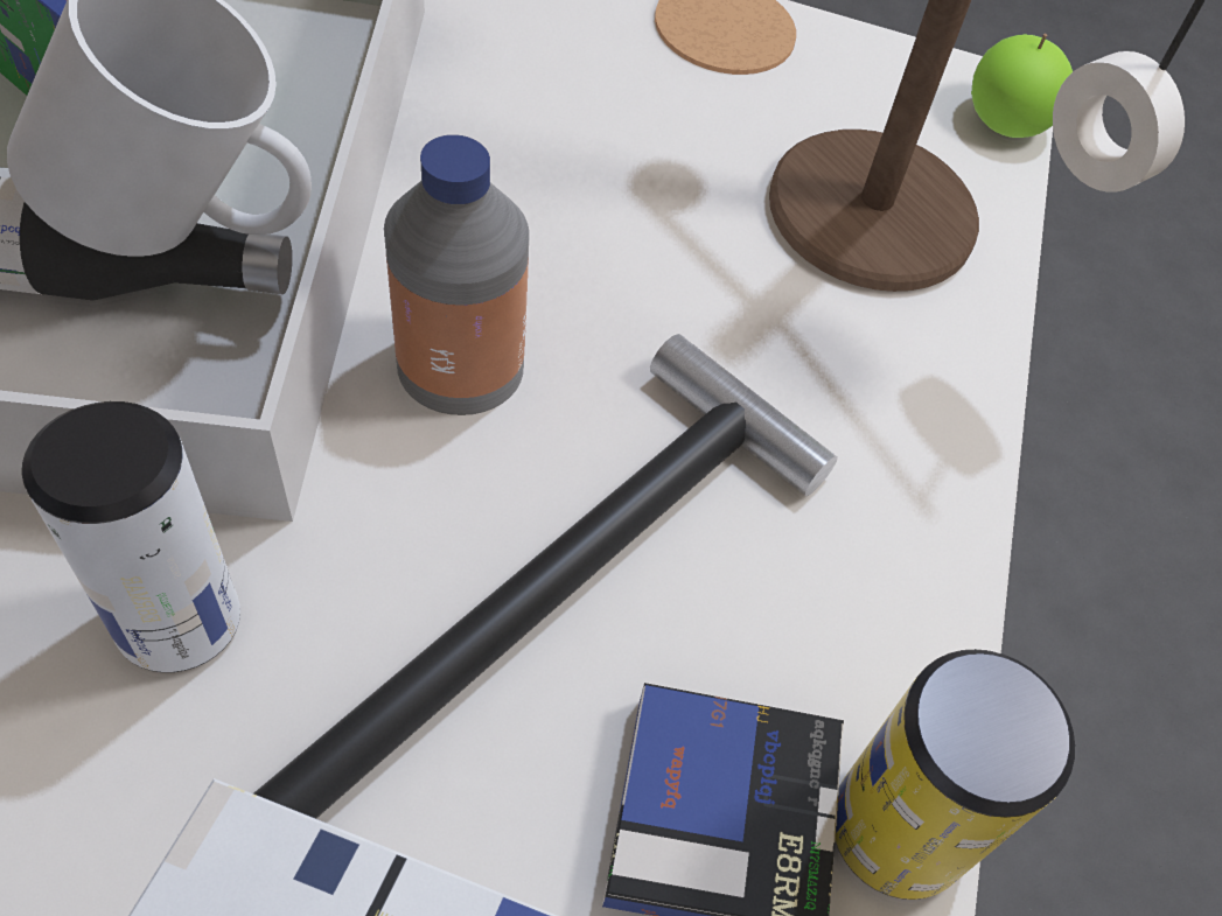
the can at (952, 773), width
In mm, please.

63mm

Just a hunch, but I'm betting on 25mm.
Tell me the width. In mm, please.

63mm

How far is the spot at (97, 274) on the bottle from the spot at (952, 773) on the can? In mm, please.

471mm

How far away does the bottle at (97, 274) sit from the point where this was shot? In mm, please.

590mm

